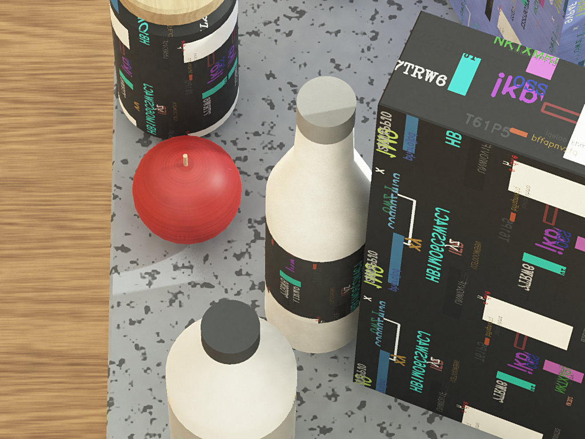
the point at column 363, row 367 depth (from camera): 129.7cm
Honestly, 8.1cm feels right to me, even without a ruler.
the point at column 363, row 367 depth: 129.7cm
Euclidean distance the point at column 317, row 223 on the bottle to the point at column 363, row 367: 13.1cm
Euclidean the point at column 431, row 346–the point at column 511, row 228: 15.9cm
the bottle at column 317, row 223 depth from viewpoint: 119.8cm
